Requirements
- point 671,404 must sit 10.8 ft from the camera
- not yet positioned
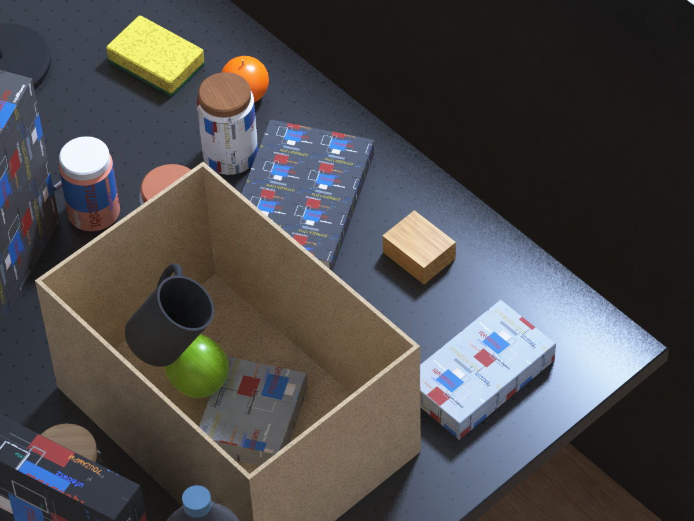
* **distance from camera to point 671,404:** 11.8 ft
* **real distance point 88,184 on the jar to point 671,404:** 3.2 ft
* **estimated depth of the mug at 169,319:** 9.4 ft
